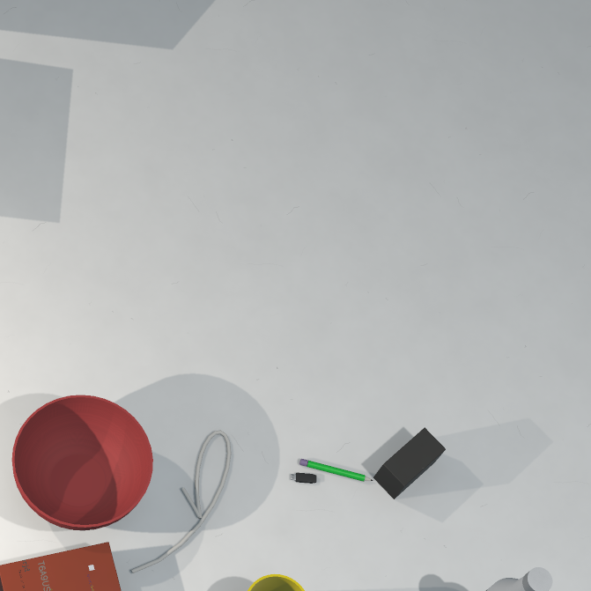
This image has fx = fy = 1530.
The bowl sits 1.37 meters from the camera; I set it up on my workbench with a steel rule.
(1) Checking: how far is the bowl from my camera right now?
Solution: The camera is 1.37 meters from the bowl.
